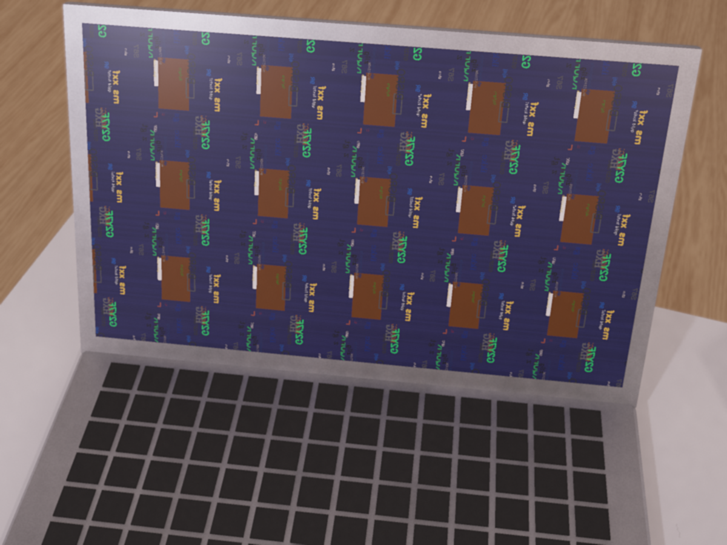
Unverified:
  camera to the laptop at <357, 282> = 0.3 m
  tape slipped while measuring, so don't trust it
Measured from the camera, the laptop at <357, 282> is 0.471 m away.
